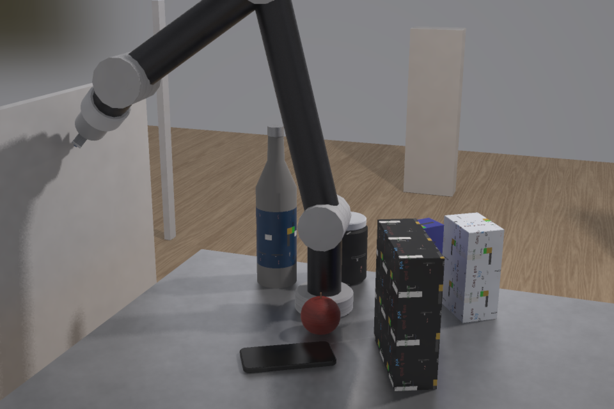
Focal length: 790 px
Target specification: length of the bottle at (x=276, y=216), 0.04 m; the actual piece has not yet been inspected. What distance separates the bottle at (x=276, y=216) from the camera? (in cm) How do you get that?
Real span ≈ 30.6 cm
Opposite edges: (276, 124), (276, 287)
Span in the image = 287 - 124 = 163 px
Depth = focal length × real span / span in the image = 790 × 30.6 / 163 = 148.3 cm
